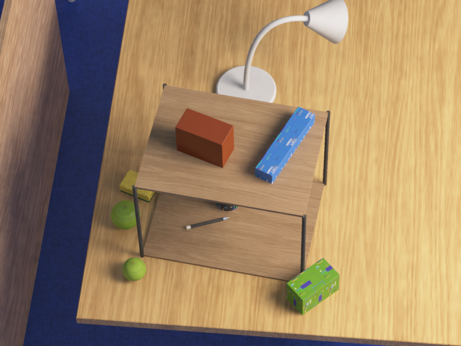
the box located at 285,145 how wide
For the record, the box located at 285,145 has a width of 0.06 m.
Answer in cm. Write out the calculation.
True span = 6.0 cm, as given
So the width is 6.0 cm.
